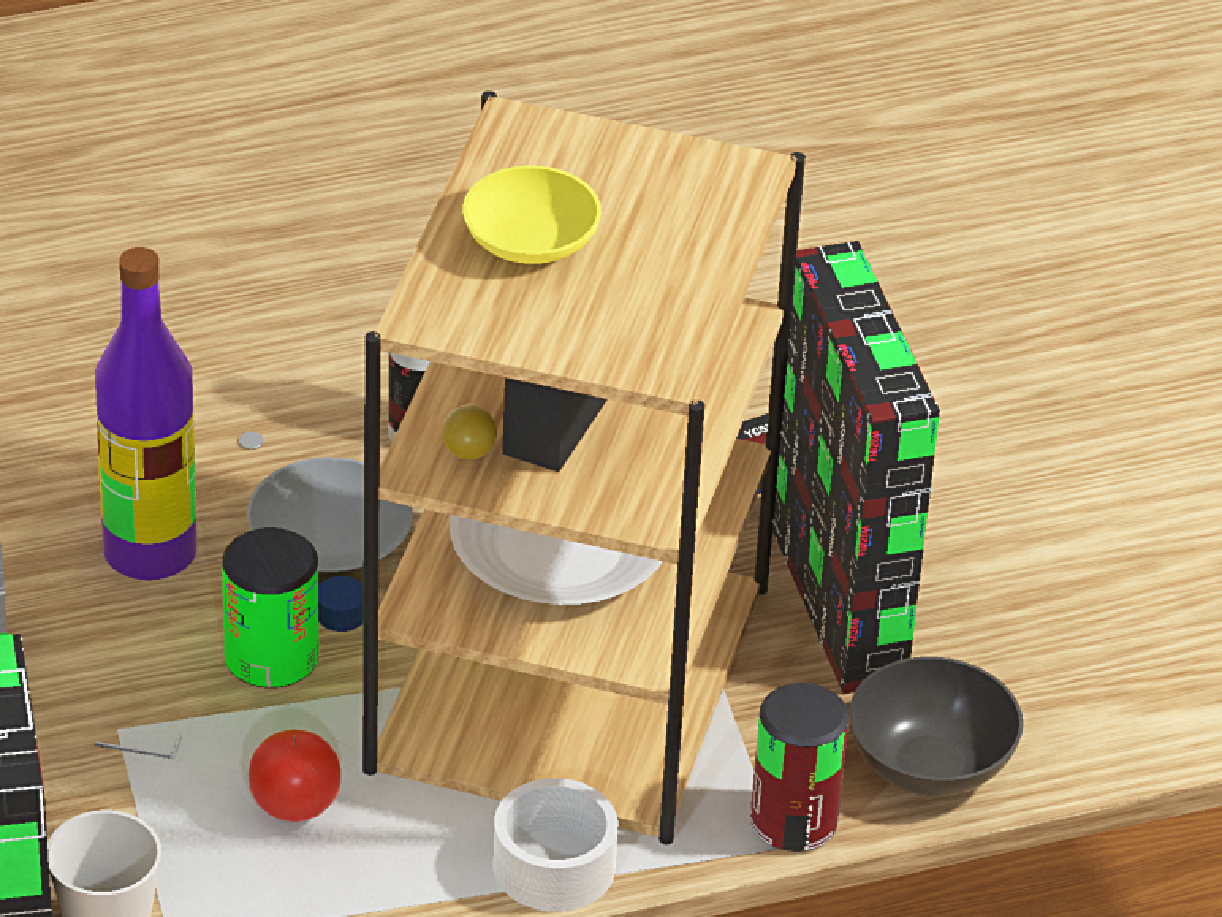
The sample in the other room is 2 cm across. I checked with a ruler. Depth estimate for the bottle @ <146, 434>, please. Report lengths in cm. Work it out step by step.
Real size ≈ 7.4 cm
Opposite edges: (97, 414), (192, 411)
Apparent size = √((192 - 97)² + (414 - 411)²) = 95 px
Focal length ≈ 4860 px
Depth = focal length · real size / apparent size = 4860 · 7.4 / 95 = 378.6 cm
